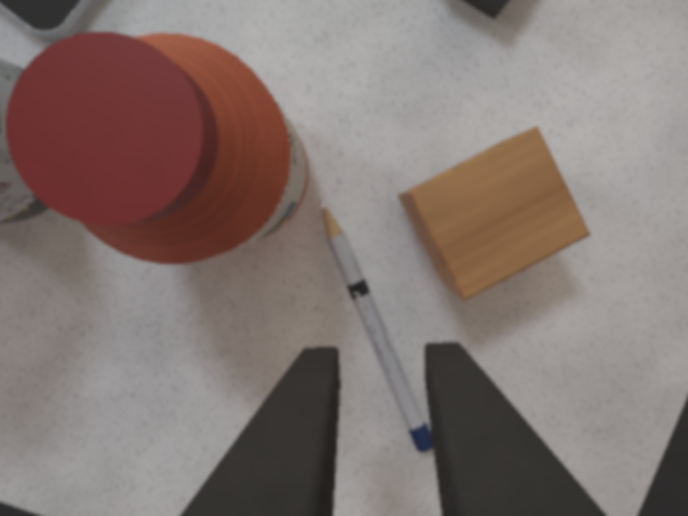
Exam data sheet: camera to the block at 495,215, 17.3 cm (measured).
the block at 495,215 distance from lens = 17.3 cm
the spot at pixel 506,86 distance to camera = 20.9 cm
